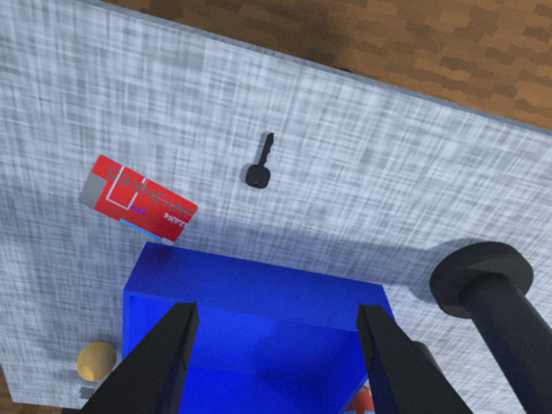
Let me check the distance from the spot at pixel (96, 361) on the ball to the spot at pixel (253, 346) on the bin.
0.17m
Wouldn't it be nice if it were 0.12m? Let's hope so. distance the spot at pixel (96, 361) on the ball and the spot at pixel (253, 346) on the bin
0.17m
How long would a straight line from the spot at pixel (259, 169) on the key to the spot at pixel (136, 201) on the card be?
0.11m
